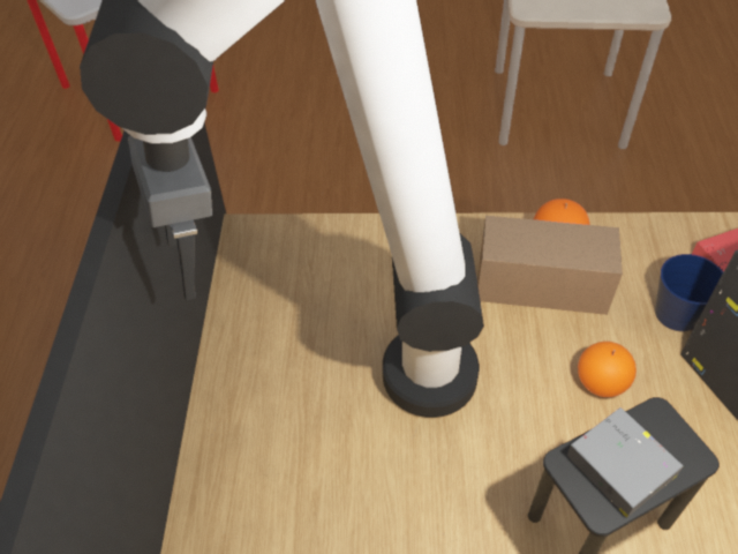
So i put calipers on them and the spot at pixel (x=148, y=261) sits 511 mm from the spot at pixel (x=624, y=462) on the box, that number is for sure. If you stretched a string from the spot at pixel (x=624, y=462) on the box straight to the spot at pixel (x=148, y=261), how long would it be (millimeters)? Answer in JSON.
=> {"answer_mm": 511}
